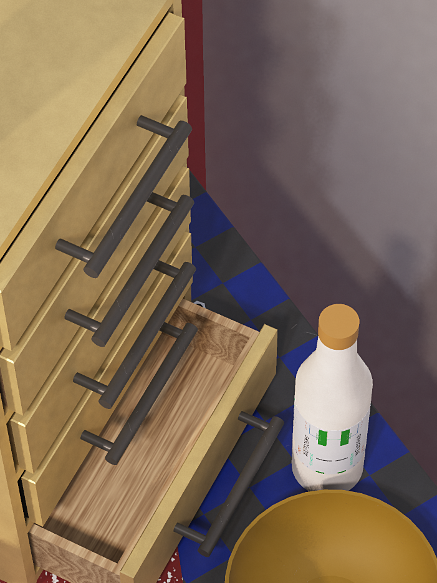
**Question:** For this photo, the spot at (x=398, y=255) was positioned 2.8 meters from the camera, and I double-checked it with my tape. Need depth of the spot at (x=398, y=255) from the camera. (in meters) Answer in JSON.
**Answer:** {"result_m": 2.8}

